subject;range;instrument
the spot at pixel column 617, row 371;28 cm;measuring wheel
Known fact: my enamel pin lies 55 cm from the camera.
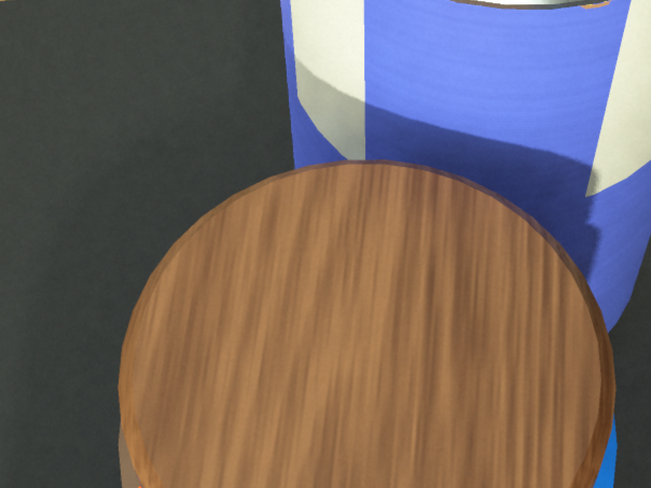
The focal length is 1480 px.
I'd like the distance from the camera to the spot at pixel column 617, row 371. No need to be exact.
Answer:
28 cm.
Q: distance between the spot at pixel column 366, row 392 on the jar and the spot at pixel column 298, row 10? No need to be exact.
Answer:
6 cm.
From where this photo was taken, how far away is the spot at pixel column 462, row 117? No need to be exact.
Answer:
20 cm.
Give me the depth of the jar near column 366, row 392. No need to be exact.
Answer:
18 cm.
